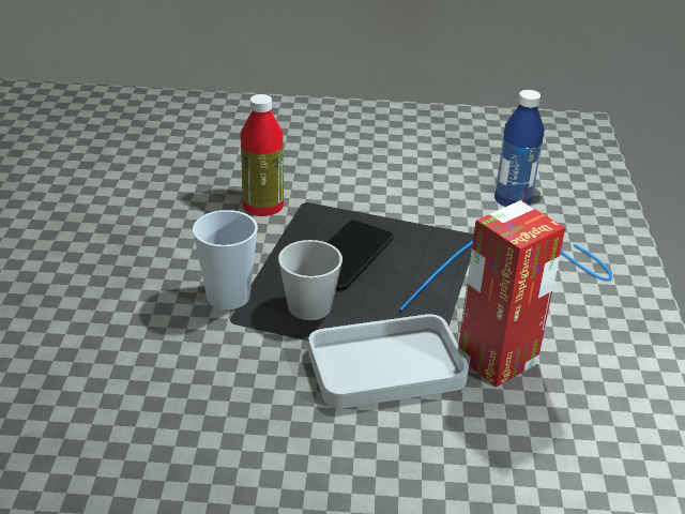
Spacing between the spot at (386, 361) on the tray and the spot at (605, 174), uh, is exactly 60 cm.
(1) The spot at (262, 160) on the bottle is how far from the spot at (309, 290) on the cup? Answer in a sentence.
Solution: The Euclidean distance from the spot at (309, 290) on the cup to the spot at (262, 160) on the bottle measures 26.2 cm.
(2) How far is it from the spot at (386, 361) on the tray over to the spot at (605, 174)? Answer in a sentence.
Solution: The distance from the spot at (386, 361) on the tray to the spot at (605, 174) is 60 cm.
